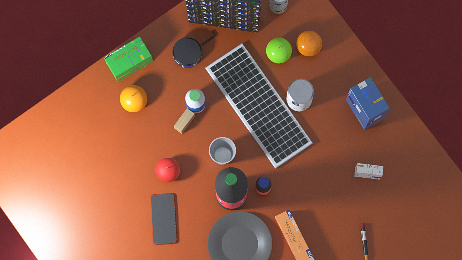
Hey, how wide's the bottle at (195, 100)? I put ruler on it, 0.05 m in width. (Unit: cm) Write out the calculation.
True size = 5.0 cm, as given
There's nothing to calculate: the width is 5.0 cm.
